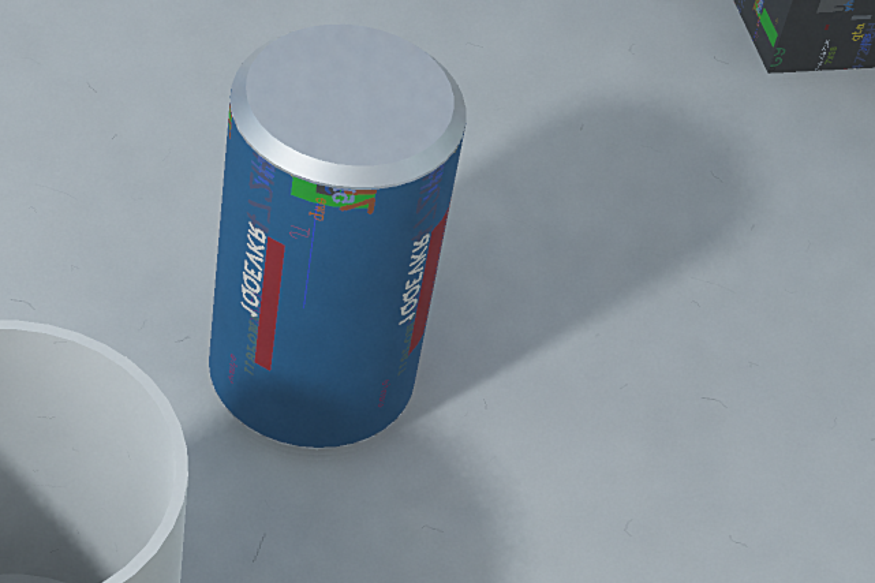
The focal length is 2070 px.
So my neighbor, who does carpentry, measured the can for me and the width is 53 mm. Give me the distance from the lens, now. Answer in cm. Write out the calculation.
Real size ≈ 5.3 cm (as stated)
Edges: (220, 227), (441, 246)
Size in the image = √((441 − 220)² + (246 − 227)²) = 222 px
Distance from the camera = focal length × real size ÷ size in the image = 2070 × 5.3 ÷ 222 = 49.4 cm
